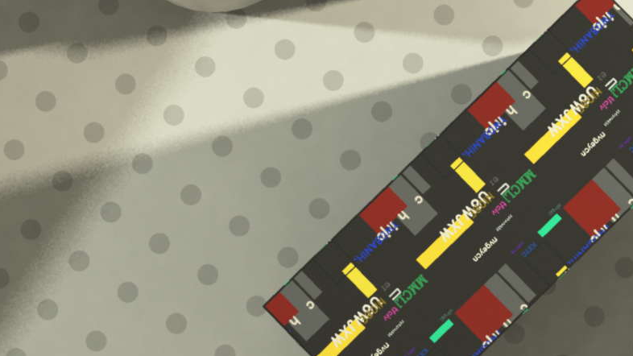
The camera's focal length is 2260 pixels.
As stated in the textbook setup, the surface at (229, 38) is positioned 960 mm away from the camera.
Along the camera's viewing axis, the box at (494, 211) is 756 mm out.
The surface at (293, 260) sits 955 mm from the camera.
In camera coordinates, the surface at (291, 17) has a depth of 960 mm.
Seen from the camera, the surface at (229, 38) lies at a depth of 960 mm.
